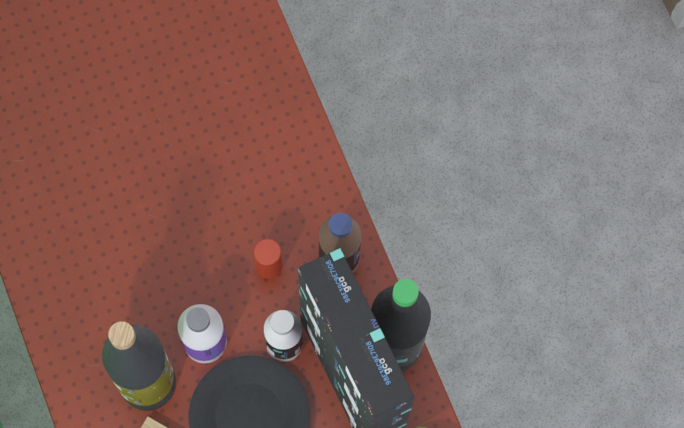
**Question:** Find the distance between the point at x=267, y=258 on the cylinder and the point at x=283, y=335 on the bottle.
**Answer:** 0.12 m

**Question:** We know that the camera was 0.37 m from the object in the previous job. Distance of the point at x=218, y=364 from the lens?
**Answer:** 2.09 m

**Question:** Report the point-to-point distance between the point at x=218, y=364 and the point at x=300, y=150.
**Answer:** 0.33 m

